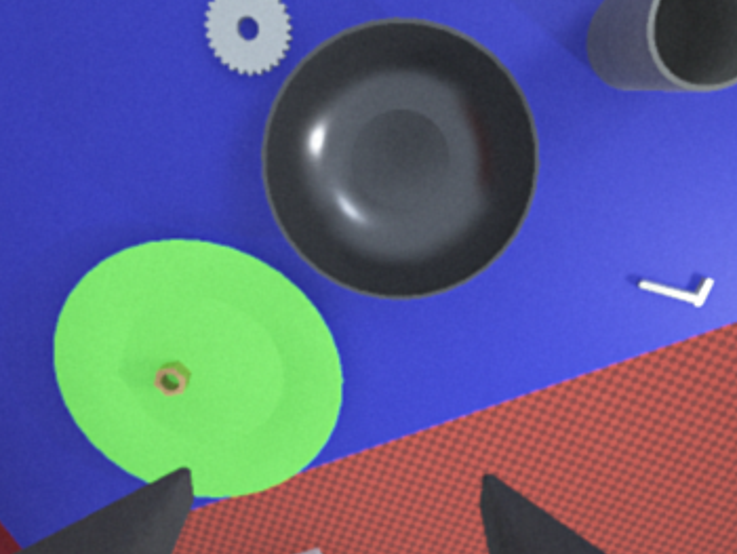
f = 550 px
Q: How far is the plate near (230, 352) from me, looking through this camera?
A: 48.3cm
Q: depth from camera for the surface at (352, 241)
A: 42.7cm
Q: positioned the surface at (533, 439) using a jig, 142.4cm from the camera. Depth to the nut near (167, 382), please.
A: 49.1cm
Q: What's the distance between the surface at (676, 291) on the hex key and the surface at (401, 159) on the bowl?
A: 24.6cm
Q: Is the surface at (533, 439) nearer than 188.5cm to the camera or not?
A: yes
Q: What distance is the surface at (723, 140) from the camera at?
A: 40.4cm
